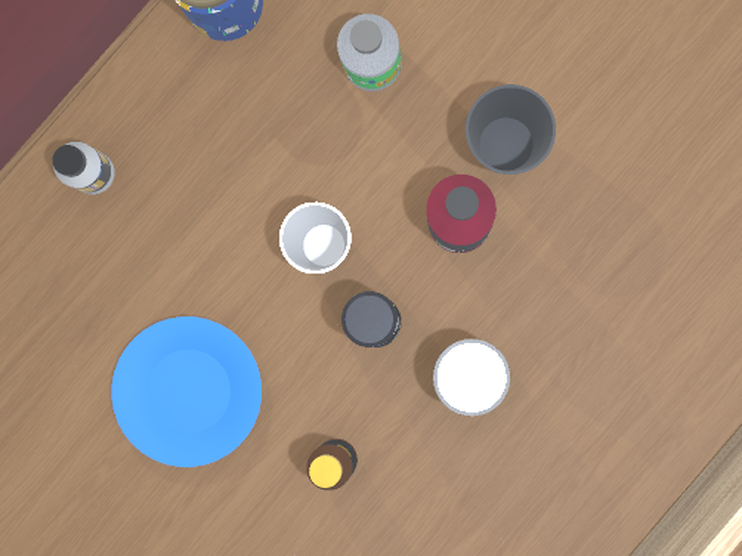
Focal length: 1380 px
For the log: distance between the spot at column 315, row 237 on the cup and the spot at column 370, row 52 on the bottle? Approximately 0.21 metres.
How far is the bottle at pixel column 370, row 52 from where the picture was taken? Approximately 1.32 metres.
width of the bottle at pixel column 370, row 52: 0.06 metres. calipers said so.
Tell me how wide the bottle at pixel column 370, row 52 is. 0.06 metres.
